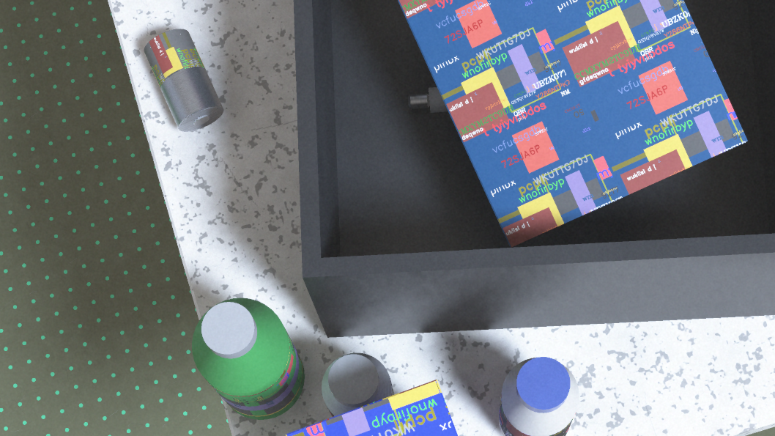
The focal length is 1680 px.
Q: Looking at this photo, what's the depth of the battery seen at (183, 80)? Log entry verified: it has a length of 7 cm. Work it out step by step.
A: True span ≈ 7.0 cm (given)
Endpoints: (162, 33), (204, 126)
Span in the image = √((204 − 162)² + (126 − 33)²) = 102 px
Distance = focal length × true span / span in the image = 1680 × 7.0 / 102 = 115.3 cm
